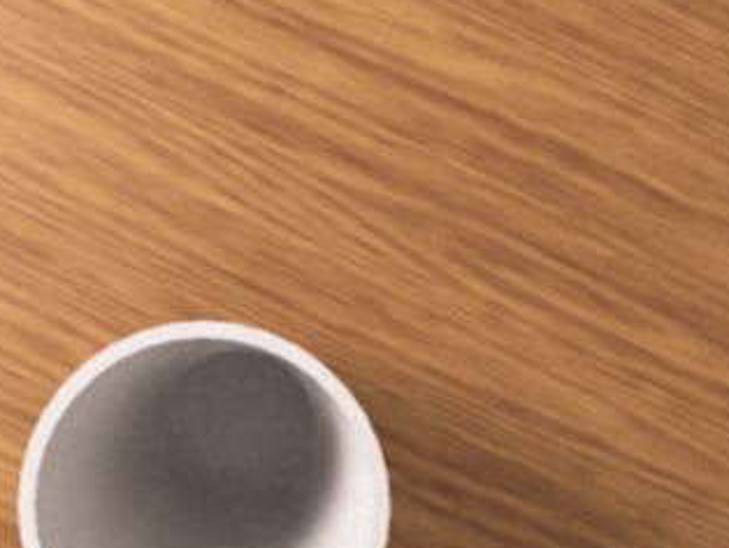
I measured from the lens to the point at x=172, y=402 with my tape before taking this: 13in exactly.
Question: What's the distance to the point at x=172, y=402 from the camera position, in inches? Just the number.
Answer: 13

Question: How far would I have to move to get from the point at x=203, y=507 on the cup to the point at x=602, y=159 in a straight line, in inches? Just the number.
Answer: 7.5

